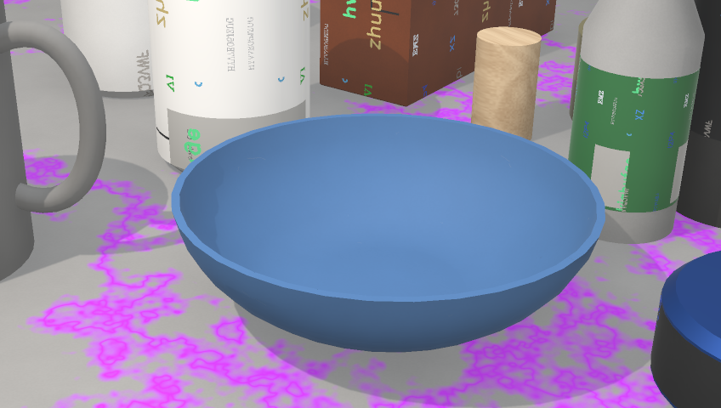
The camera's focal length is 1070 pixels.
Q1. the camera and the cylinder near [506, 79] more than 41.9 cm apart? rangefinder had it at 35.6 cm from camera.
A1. no

